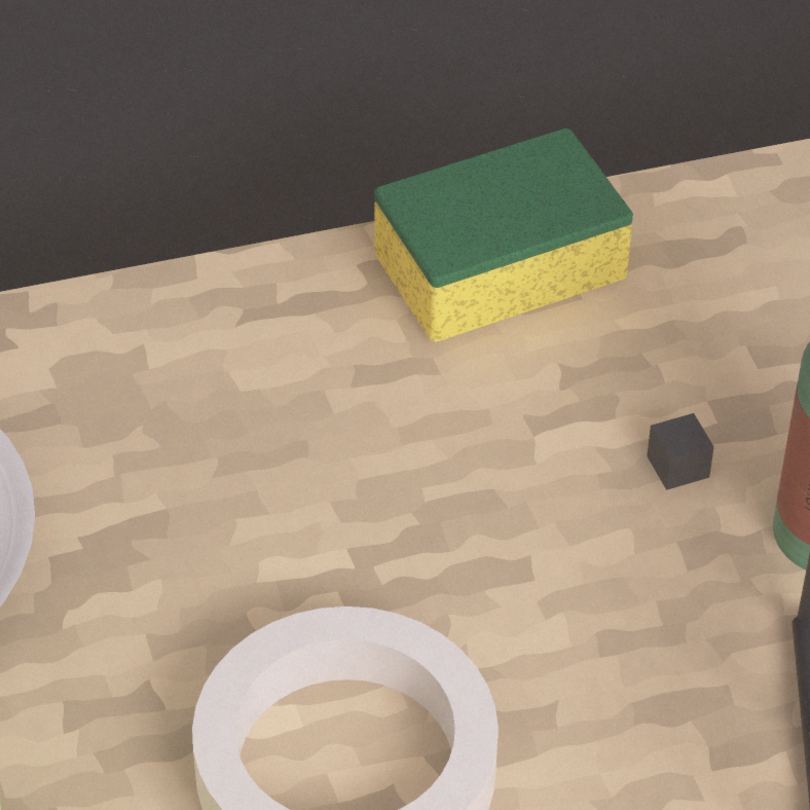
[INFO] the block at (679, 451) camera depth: 100.6cm
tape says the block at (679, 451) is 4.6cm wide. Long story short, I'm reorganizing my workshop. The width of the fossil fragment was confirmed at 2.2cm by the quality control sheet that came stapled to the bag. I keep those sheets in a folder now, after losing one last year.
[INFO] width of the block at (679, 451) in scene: 4.6cm
